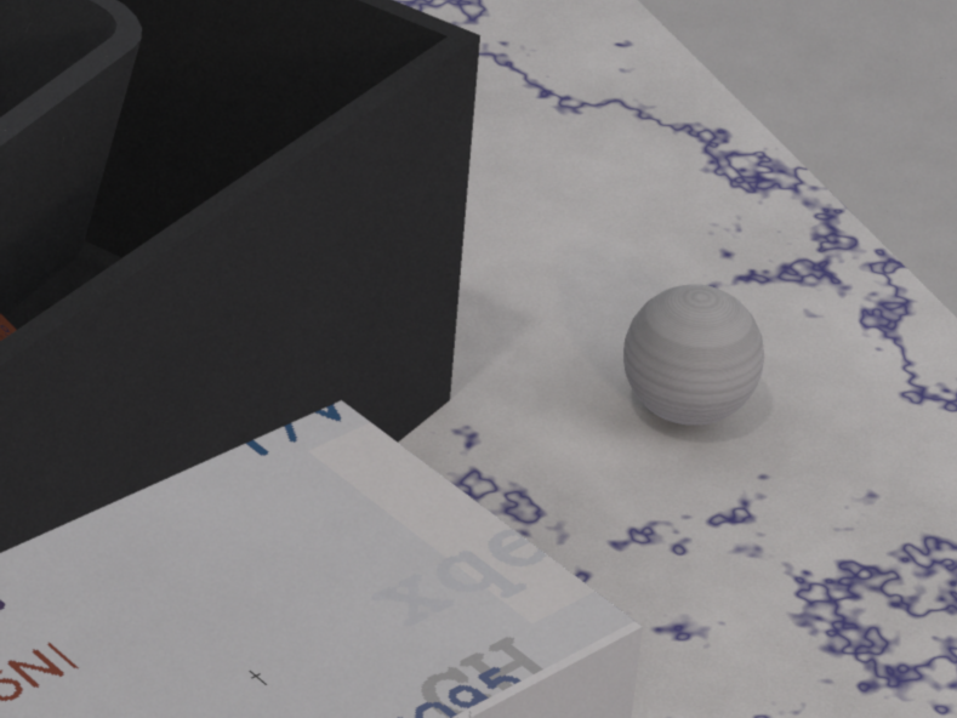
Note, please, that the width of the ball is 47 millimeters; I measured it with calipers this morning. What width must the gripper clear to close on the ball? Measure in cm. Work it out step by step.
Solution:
Physical size = 4.7 cm (given)
There's nothing to calculate: the width is 4.7 cm.
